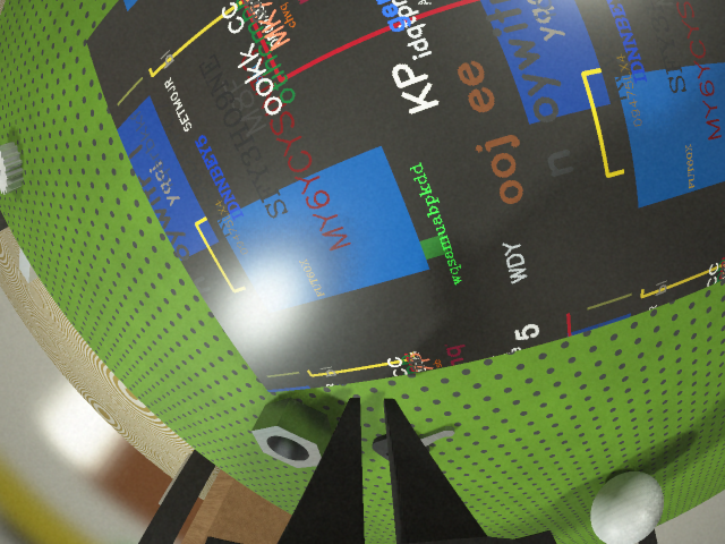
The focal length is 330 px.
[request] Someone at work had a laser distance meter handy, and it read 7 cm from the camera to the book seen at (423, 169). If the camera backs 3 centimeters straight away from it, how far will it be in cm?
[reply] 10 centimeters
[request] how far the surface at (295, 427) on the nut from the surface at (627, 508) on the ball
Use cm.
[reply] 21.4 centimeters
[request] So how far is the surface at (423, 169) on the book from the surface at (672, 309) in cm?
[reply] 13.1 centimeters
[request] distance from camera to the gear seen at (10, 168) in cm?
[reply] 12.8 centimeters
